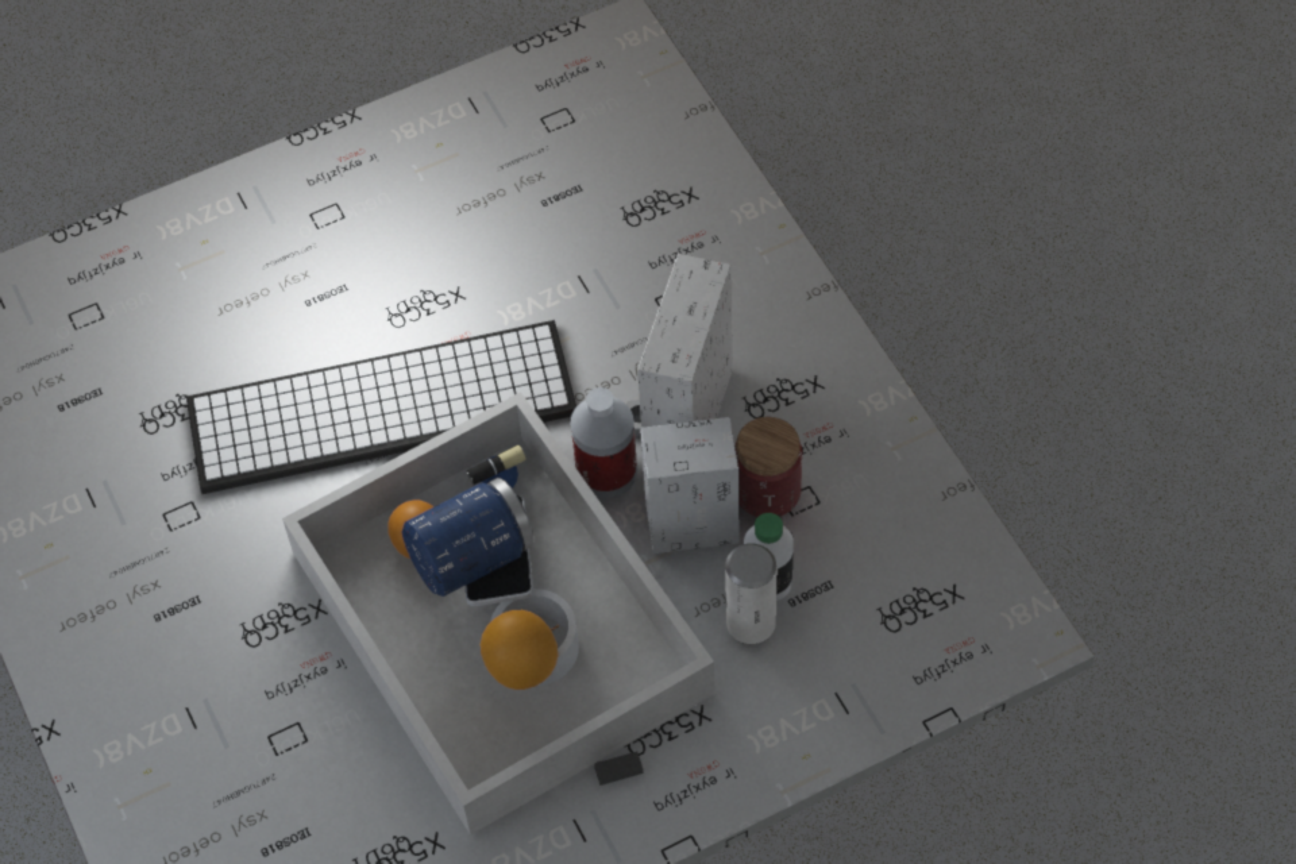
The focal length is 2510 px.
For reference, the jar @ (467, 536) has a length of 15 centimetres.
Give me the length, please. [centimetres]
15 centimetres.
